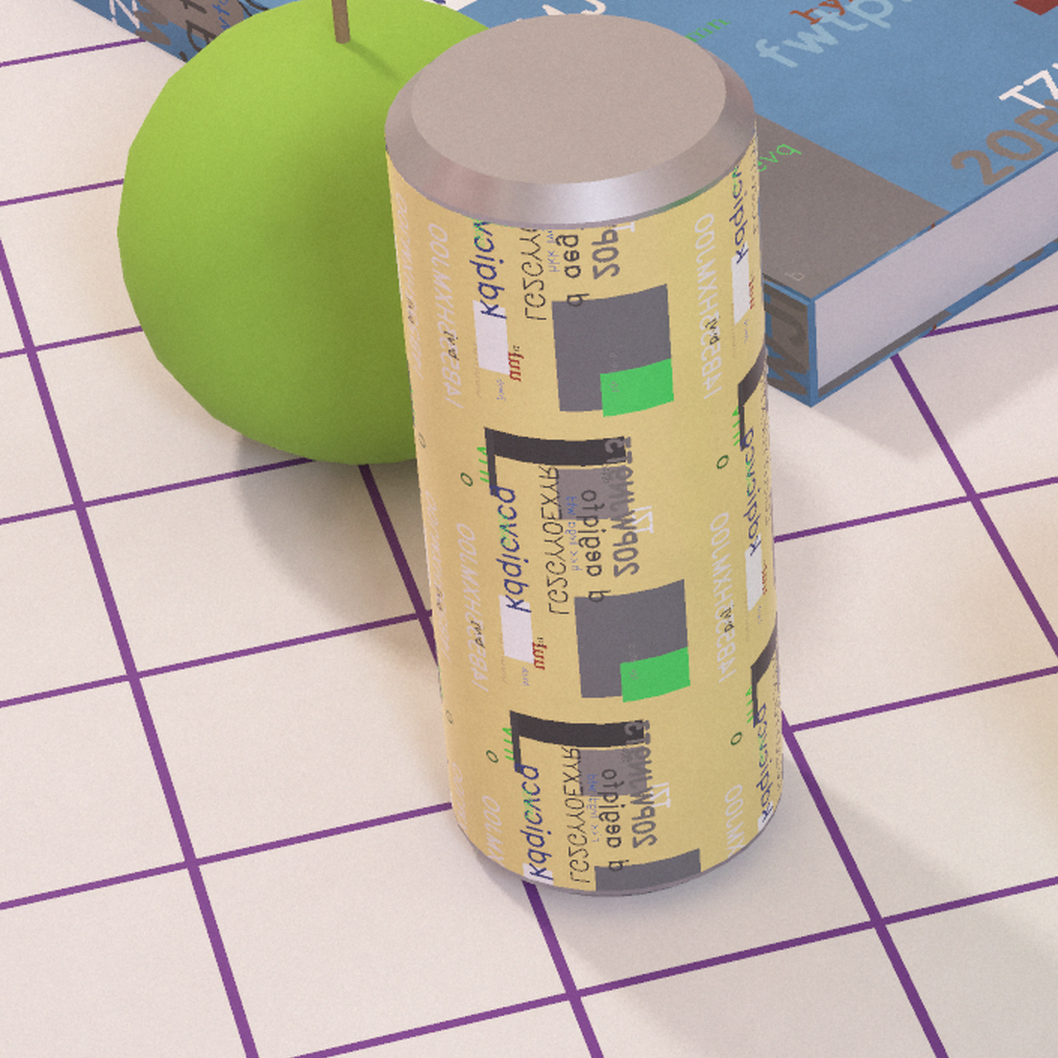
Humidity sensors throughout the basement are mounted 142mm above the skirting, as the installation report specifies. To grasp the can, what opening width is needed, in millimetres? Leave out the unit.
52

